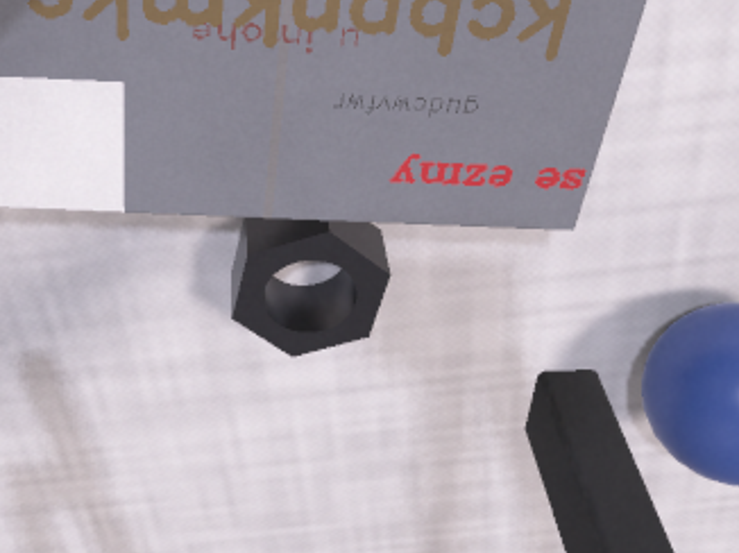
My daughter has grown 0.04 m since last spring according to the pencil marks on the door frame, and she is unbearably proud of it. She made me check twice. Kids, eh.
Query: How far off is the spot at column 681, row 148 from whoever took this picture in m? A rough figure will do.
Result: About 0.24 m
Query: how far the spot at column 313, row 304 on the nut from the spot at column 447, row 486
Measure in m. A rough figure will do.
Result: About 0.09 m
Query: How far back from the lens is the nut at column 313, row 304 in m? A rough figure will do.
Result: About 0.24 m
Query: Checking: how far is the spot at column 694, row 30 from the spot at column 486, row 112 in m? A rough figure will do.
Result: About 0.06 m
